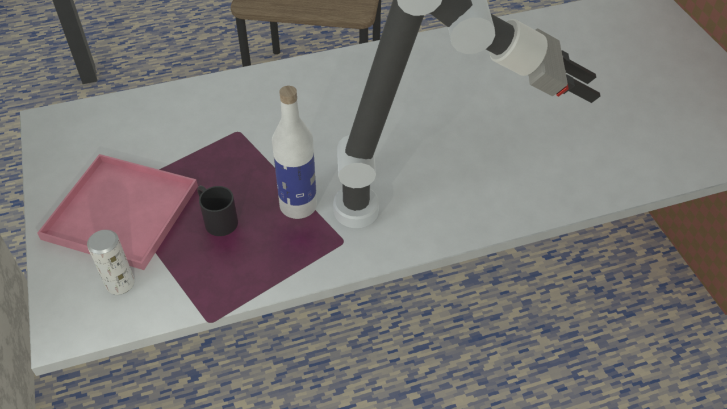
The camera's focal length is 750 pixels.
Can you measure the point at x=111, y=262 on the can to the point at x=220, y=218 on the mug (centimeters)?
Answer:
22 cm
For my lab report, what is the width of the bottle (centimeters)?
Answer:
7 cm
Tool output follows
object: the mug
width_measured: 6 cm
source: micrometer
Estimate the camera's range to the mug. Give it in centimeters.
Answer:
137 cm
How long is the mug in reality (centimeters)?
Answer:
9 cm
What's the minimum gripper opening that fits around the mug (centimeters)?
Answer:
6 cm
